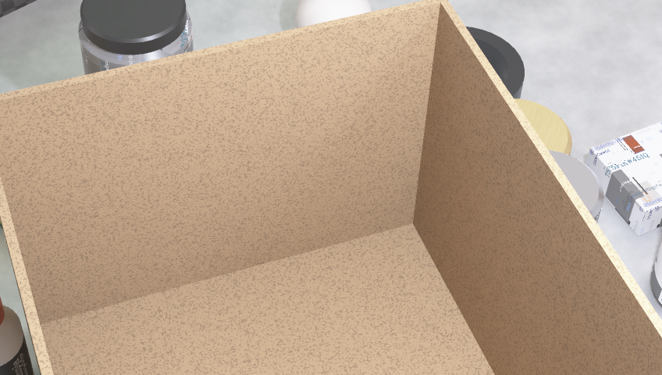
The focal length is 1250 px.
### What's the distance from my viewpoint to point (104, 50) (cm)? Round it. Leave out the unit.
89

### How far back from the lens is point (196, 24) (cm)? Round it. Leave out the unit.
110

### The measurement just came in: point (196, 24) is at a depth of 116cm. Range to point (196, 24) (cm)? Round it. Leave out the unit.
116

